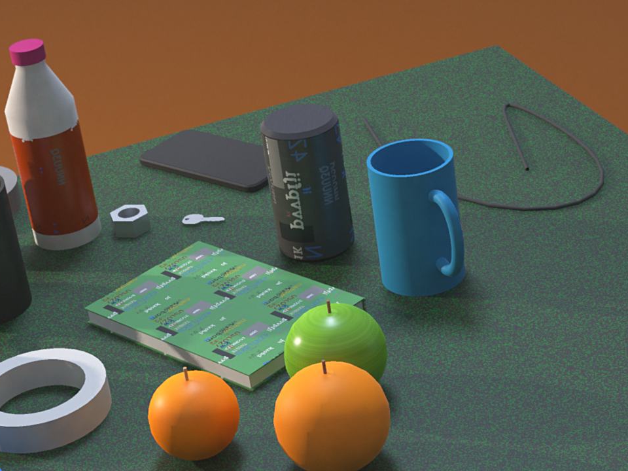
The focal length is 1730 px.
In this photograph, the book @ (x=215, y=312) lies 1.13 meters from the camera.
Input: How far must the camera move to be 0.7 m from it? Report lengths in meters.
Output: 0.43
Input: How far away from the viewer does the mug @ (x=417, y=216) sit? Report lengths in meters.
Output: 1.11
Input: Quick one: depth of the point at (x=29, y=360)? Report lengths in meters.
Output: 1.09
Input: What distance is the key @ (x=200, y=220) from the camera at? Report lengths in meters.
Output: 1.27
